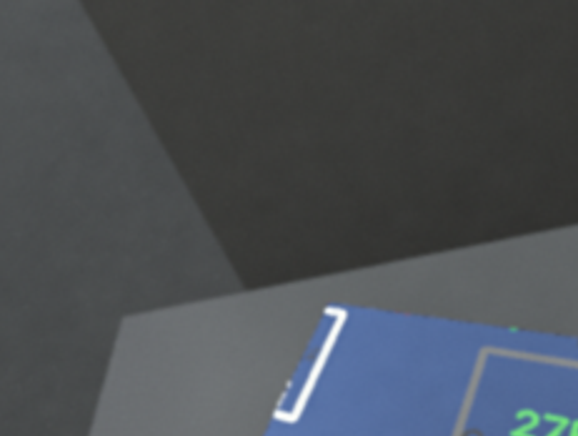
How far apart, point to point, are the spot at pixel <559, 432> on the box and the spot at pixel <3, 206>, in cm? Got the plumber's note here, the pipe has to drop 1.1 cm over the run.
197.5 cm
